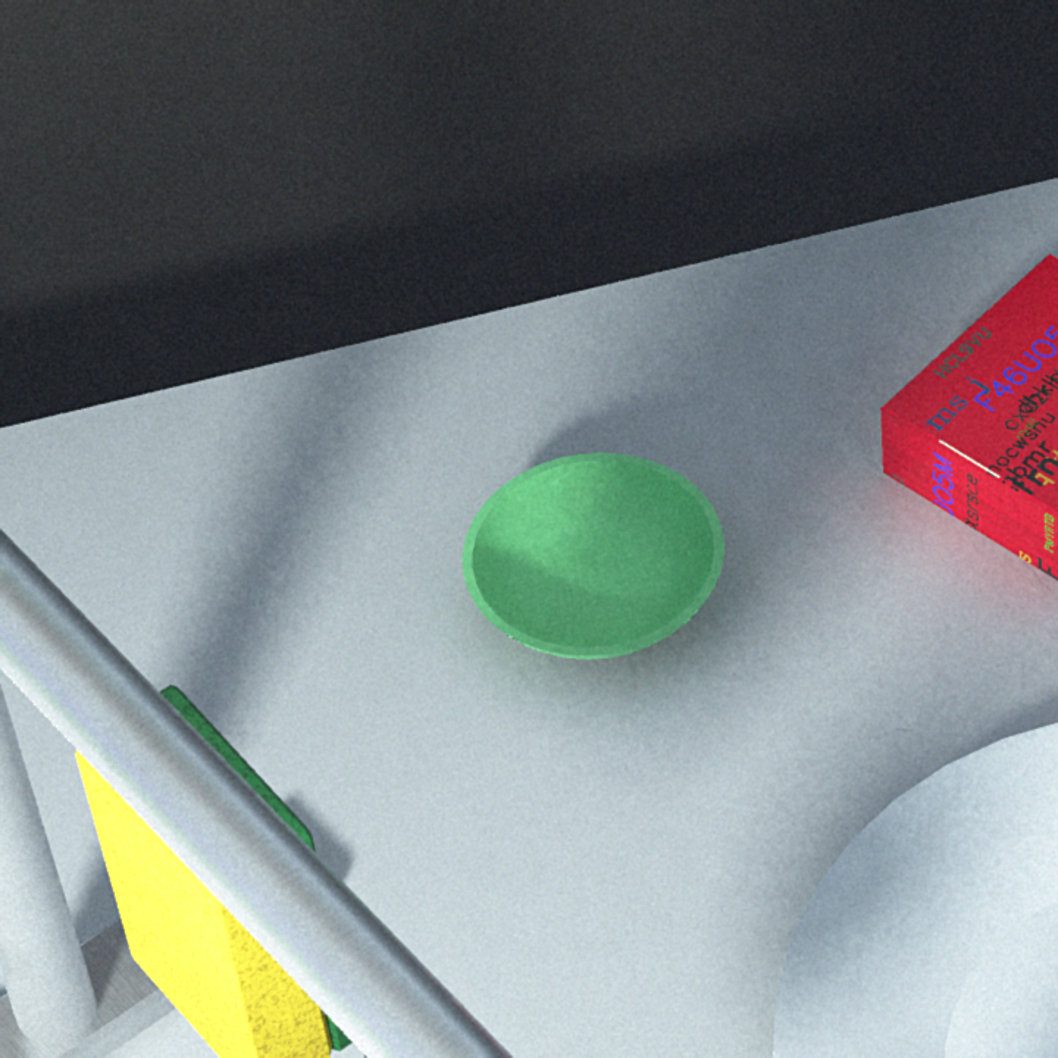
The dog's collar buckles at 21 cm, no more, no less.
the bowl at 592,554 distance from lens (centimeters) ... 127
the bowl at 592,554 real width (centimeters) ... 8
